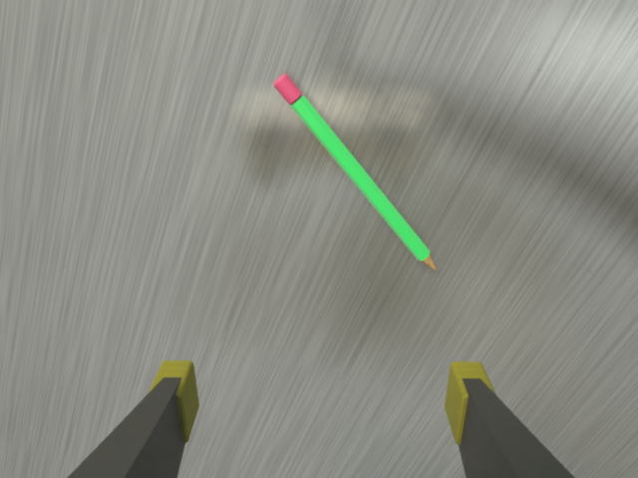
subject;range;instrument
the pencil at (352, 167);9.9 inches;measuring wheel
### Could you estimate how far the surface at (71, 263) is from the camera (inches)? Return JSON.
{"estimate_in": 11.5}

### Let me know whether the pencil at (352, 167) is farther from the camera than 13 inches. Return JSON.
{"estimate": false}

